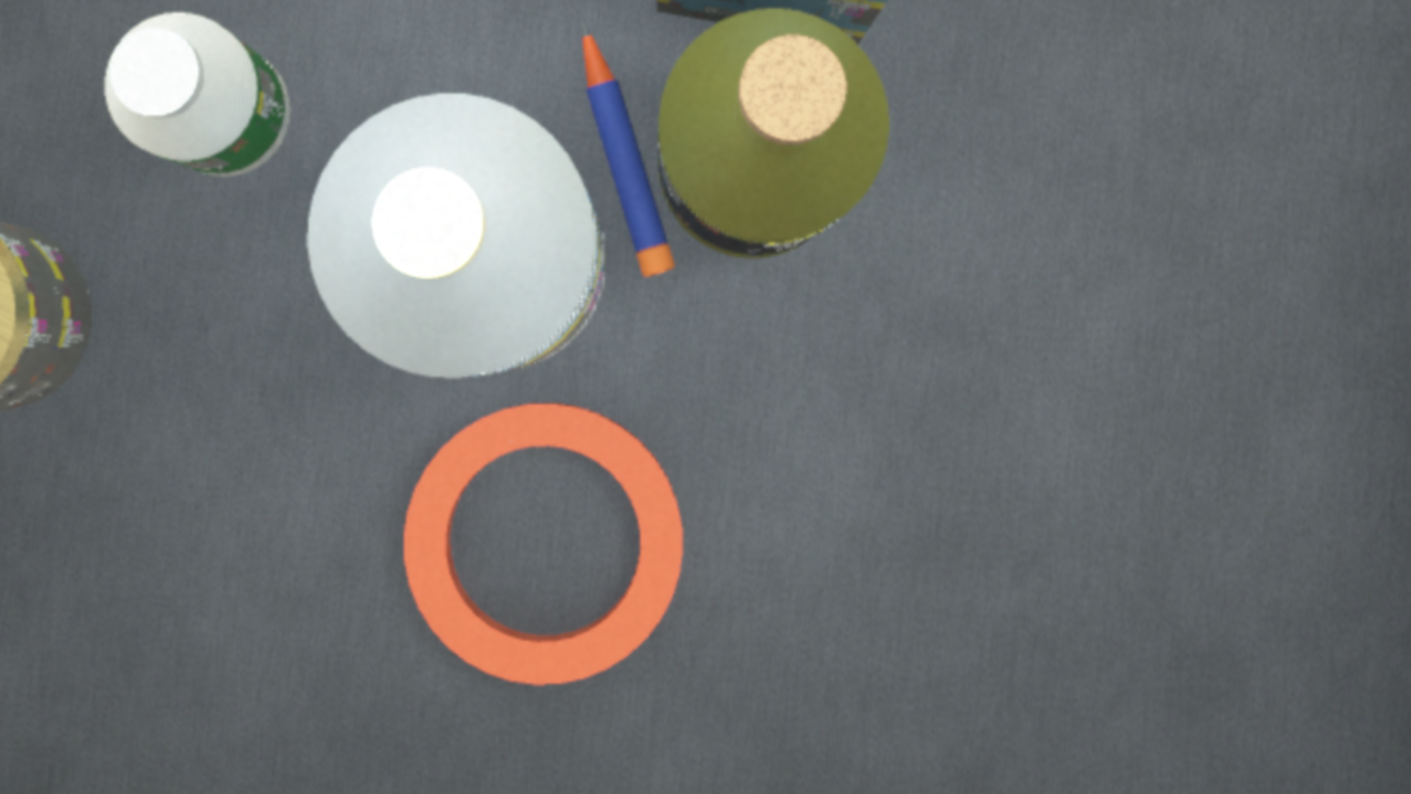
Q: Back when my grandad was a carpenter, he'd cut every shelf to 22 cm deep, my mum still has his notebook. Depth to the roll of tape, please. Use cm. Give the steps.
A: Physical size ≈ 10.7 cm
Opposite edges: (405, 542), (682, 542)
Size in pixels = 682 - 405 = 277 px
Focal length ≈ 2560 px
Depth = focal length · physical size / size in pixels = 2560 · 10.7 / 277 = 98.9 cm
